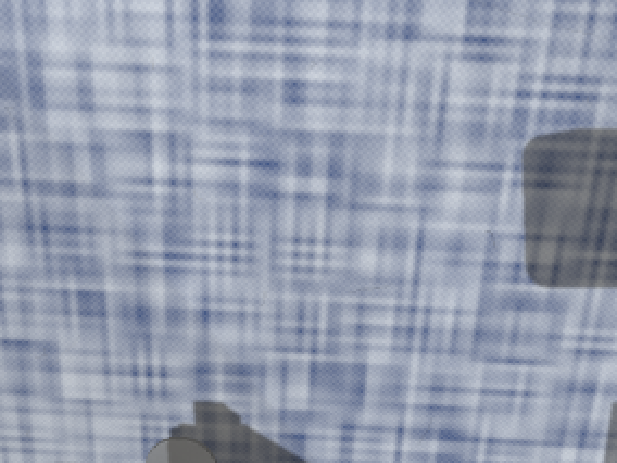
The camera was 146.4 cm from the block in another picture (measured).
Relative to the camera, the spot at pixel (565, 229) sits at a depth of 18.9 cm.
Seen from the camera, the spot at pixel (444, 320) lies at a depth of 19.8 cm.
